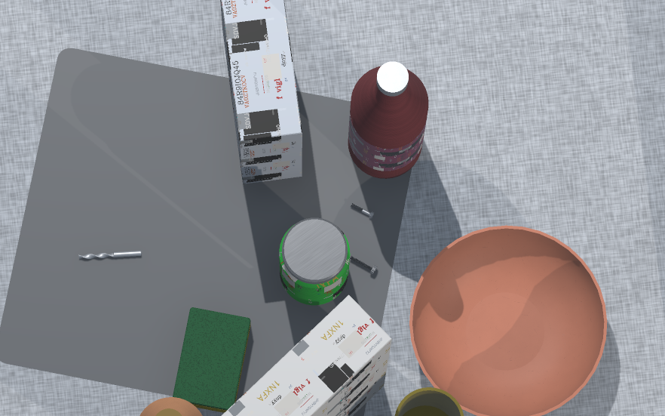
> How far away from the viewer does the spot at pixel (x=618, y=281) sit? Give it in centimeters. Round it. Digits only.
378
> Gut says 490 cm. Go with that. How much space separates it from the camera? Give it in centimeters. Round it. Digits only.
378
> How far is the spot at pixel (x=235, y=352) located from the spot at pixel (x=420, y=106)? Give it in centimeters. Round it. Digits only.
33
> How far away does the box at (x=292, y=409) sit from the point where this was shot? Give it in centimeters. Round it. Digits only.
344
